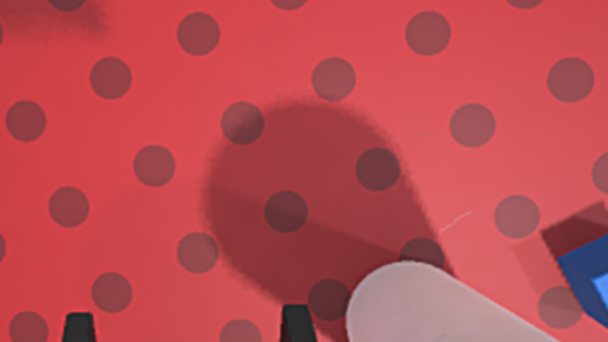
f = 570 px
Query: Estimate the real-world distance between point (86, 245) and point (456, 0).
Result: 18.2 centimetres
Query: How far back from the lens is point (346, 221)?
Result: 25 centimetres
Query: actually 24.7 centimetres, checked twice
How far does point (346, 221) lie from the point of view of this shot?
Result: 24.7 centimetres
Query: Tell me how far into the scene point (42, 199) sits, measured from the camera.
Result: 22.8 centimetres
